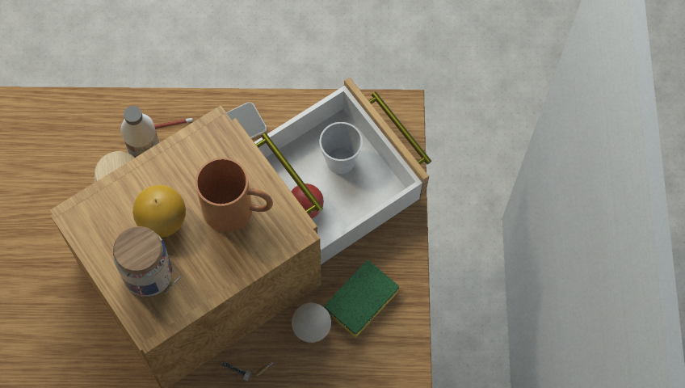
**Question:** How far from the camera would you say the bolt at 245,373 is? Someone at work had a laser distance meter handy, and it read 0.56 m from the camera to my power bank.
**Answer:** 2.02 m

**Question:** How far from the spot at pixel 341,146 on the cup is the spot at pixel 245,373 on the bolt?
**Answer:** 0.44 m

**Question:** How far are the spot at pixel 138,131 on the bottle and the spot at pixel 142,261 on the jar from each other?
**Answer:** 0.37 m

